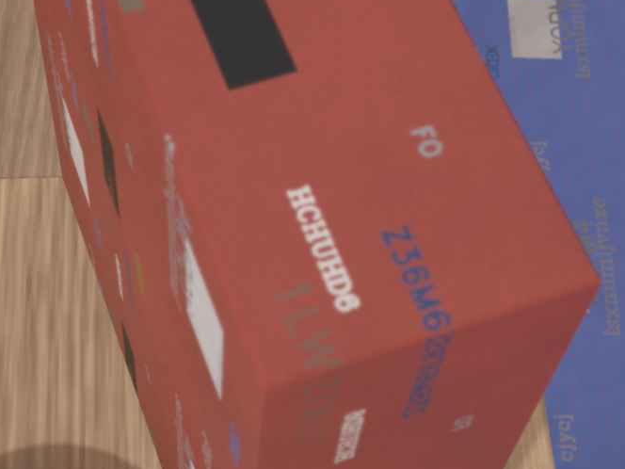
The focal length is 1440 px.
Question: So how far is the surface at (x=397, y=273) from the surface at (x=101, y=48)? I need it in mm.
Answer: Around 91 mm.

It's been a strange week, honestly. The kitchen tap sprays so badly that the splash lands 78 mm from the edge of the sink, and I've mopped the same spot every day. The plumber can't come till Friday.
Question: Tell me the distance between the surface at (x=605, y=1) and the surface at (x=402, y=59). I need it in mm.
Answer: Around 1178 mm.

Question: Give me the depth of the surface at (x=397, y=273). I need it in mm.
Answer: Around 229 mm.

